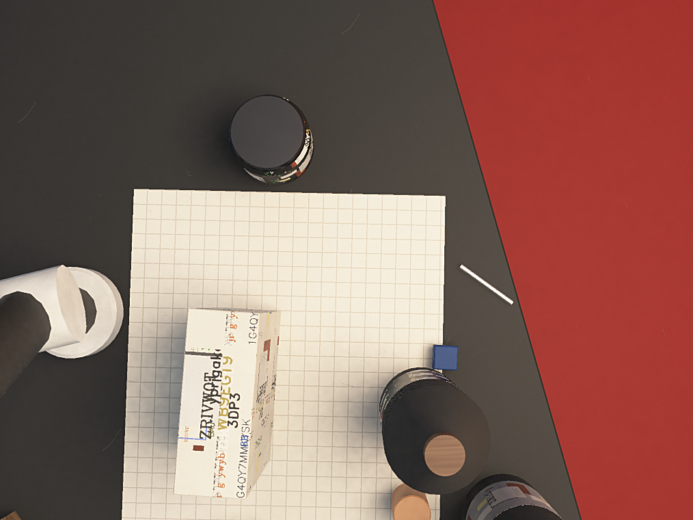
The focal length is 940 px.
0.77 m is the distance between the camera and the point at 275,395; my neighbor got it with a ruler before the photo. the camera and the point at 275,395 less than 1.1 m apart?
yes
